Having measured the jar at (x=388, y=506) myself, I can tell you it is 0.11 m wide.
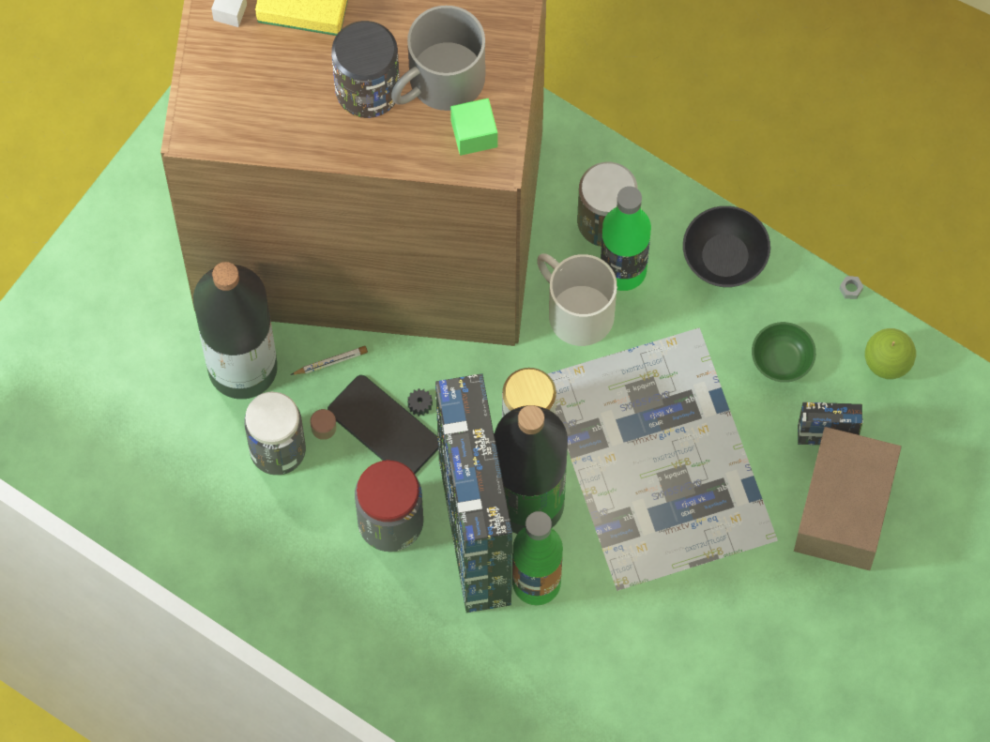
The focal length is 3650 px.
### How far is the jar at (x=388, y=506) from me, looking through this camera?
5.93 m.

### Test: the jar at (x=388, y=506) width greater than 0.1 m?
yes

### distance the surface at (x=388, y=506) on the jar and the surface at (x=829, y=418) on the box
I get 0.75 m.

